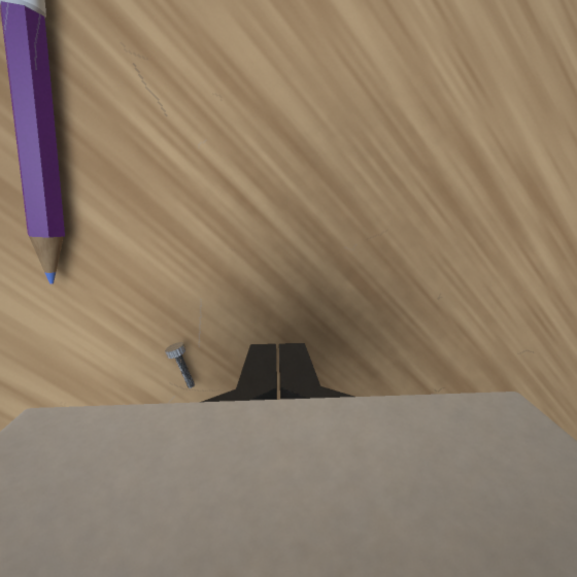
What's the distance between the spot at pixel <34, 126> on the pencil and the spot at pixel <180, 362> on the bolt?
9cm.
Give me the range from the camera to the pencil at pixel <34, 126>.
9cm.
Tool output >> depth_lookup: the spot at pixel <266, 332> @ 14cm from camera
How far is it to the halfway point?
7cm.
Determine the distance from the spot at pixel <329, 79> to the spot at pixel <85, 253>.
11cm.
